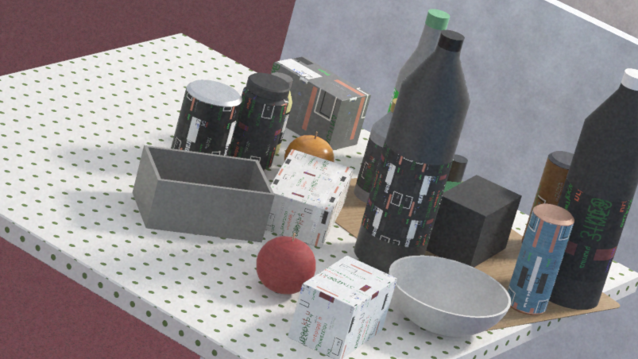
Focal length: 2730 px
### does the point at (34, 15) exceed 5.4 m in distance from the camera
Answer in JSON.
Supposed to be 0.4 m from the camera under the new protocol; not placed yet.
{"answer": true}

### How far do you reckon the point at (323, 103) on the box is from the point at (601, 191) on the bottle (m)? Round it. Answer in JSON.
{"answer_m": 0.5}

